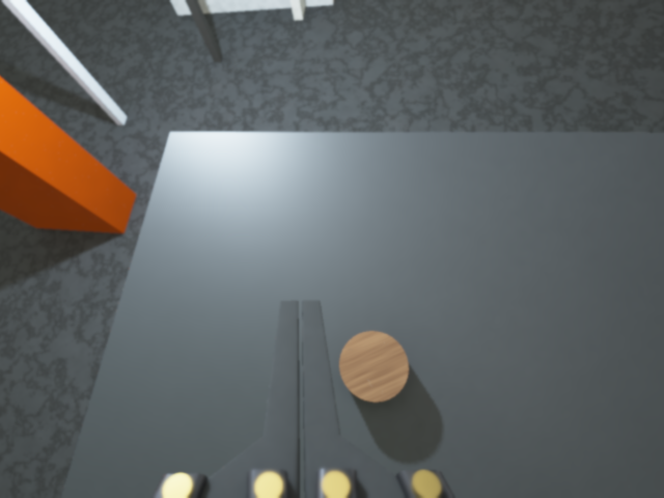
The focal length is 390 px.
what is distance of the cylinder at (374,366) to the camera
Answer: Around 33.5 cm
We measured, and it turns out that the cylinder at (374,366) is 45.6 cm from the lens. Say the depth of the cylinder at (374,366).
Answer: 45.6 cm
